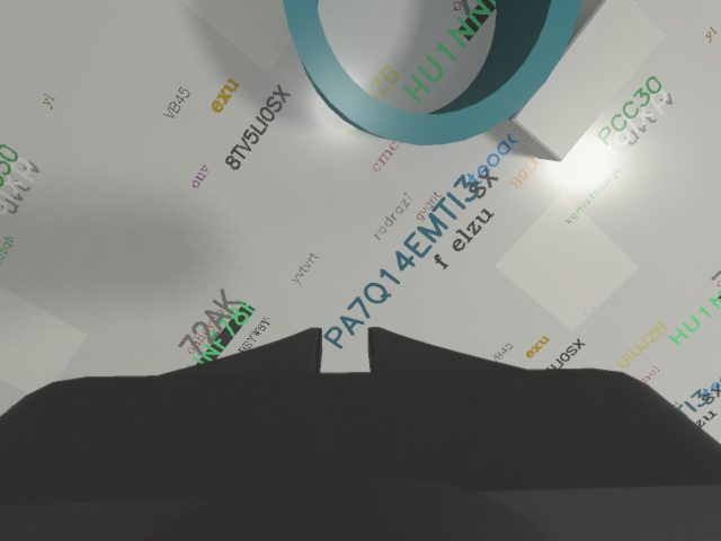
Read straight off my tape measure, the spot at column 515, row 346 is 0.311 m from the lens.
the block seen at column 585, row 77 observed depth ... 0.223 m
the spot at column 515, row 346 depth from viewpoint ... 0.311 m
